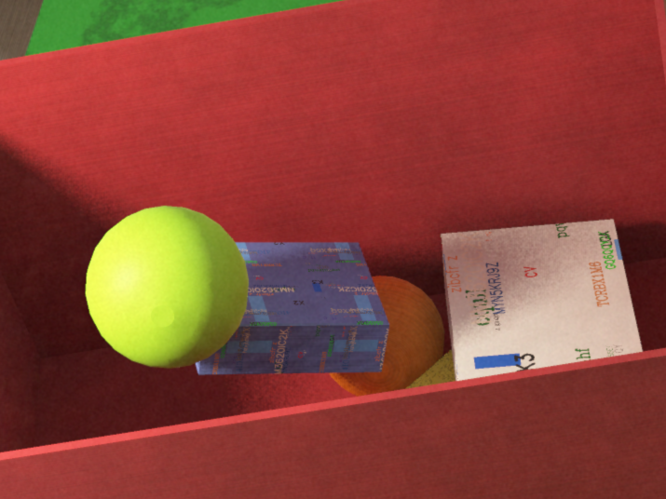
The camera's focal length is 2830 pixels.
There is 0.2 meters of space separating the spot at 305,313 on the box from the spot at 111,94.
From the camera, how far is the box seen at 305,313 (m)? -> 1.85 meters.
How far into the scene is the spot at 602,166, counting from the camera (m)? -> 1.95 meters.
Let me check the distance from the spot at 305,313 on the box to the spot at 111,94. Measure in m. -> 0.2 meters.
